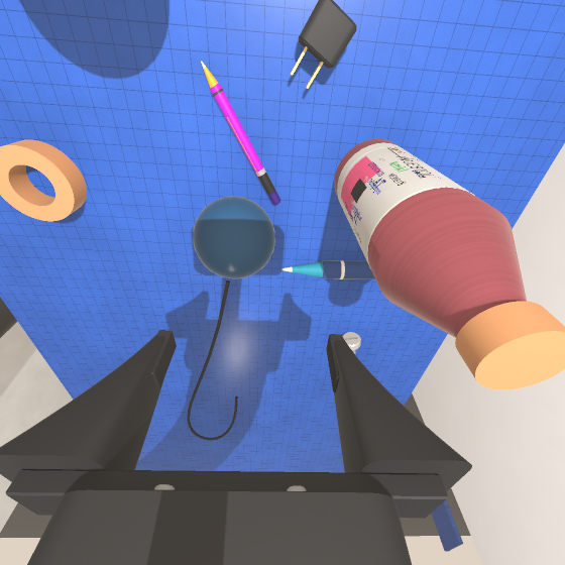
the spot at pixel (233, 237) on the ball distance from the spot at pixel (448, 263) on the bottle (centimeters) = 14
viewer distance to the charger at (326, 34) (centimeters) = 16
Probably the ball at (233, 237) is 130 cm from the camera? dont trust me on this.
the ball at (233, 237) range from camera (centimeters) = 20
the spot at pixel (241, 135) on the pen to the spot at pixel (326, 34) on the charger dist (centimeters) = 8
